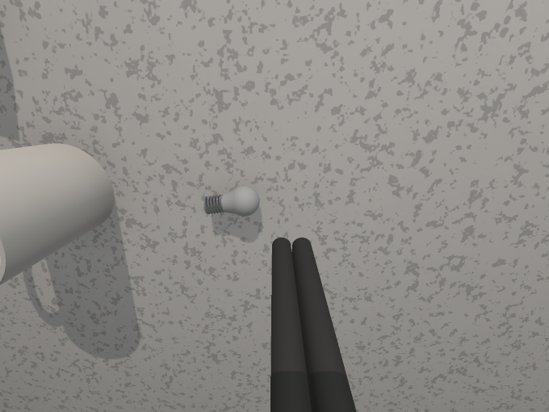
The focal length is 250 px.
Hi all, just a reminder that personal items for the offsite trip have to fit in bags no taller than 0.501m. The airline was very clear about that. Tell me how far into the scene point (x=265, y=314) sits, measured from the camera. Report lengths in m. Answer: 0.286m
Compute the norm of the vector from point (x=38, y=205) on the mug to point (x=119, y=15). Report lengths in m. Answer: 0.153m
